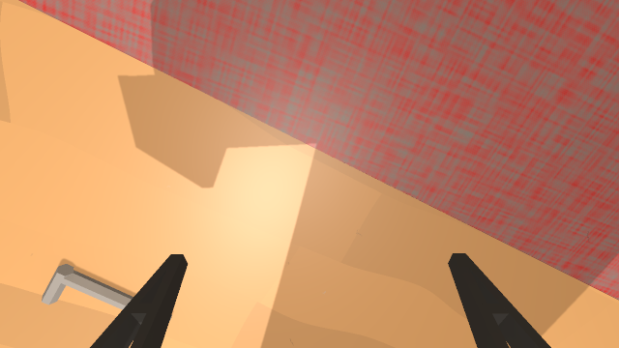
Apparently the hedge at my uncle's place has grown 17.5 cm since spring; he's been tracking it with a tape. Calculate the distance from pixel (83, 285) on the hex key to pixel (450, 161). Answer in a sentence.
The segment joining pixel (83, 285) on the hex key and pixel (450, 161) has a length of 19.9 cm.
